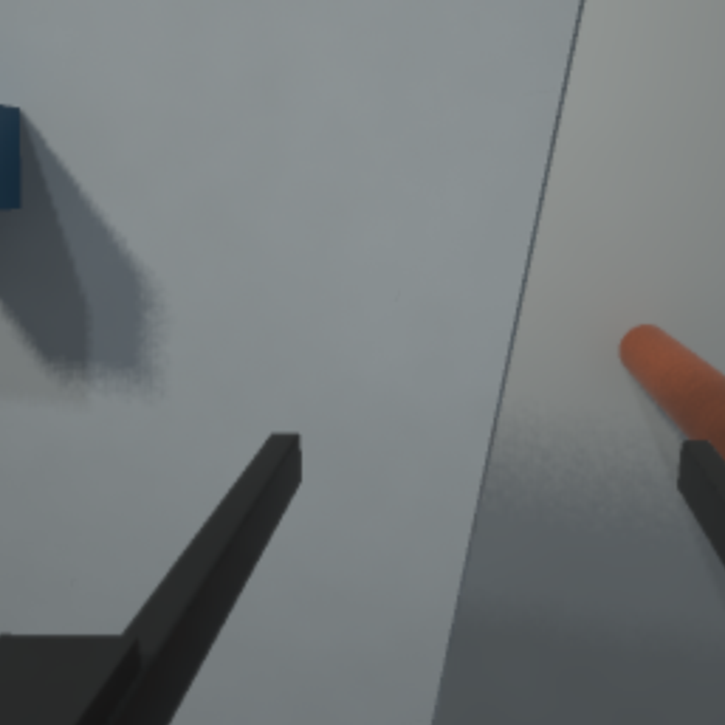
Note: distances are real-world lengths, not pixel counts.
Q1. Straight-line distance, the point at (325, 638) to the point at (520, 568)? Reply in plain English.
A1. Around 97.6 cm.

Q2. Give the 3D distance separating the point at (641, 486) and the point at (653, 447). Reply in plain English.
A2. About 7.6 cm apart.

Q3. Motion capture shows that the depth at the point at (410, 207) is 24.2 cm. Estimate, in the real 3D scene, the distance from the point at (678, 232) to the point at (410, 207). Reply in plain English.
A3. I get 91 cm.

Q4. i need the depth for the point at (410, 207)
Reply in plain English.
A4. 24.2 cm, going by the figure you gave.

